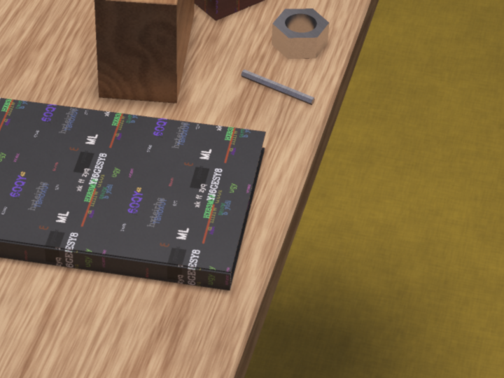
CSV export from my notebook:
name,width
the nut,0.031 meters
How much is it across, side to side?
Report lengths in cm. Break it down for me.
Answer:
Real size ≈ 3.1 cm, as given
So the width is 3.1 cm.
